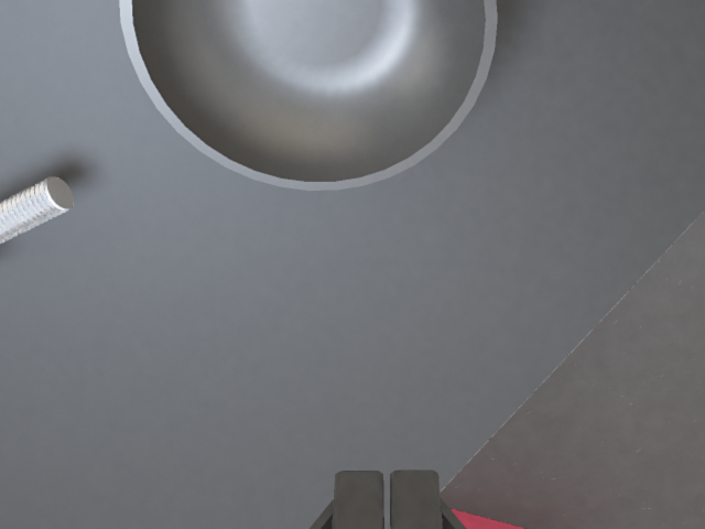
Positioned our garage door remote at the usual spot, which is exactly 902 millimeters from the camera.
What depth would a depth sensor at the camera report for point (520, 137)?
238 millimeters
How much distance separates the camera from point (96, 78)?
229 millimeters
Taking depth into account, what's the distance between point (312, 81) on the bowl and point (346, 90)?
11 millimeters
